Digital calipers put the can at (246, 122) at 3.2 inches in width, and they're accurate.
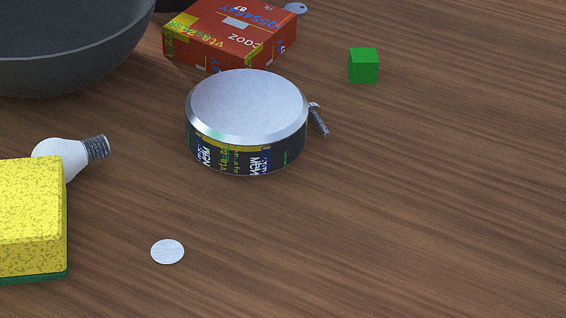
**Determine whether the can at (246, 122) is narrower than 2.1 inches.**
No.

